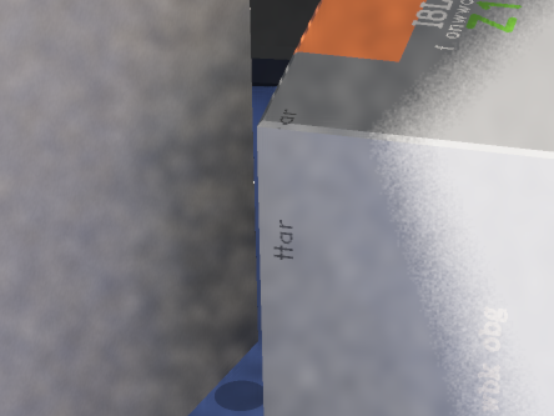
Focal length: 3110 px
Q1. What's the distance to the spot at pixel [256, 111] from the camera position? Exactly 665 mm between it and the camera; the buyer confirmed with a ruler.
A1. 665 mm

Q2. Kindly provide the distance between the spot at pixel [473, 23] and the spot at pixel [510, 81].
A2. about 21 mm

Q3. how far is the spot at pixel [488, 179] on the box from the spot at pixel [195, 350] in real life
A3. about 84 mm

